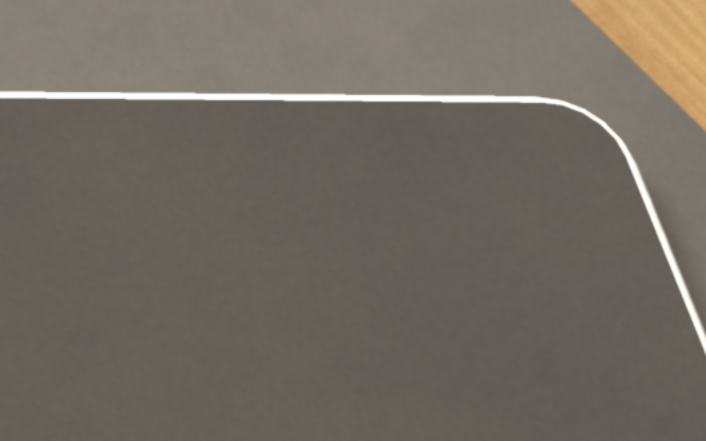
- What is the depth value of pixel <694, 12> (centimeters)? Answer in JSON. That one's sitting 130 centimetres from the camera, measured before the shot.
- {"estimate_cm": 130}
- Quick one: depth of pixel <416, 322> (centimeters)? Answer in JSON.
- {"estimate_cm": 30.9}
